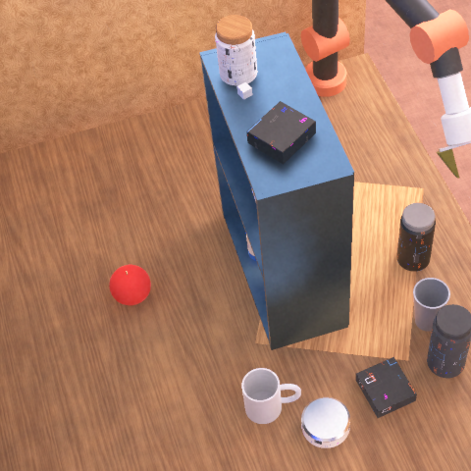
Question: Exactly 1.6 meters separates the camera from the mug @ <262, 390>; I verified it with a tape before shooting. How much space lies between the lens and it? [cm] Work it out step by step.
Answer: Distance from the camera = 160.0 cm (from the question)
There's nothing to calculate: the depth is 160.0 cm.
